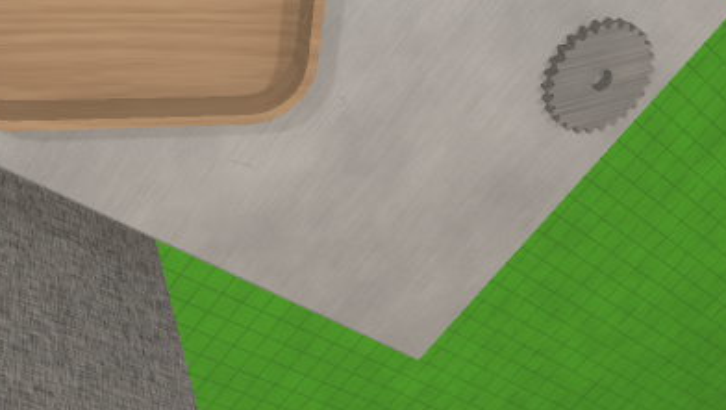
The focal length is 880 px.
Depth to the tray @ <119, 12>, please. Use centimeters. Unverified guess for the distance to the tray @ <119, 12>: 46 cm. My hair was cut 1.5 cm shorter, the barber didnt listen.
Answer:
34.8
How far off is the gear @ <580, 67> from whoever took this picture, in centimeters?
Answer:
43
